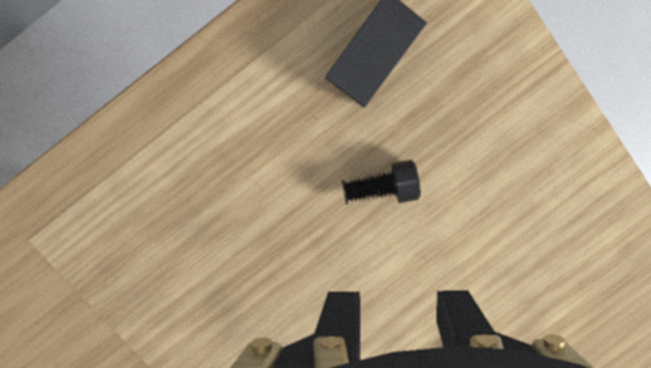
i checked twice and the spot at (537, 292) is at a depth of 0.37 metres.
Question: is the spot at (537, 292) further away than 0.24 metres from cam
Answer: Yes

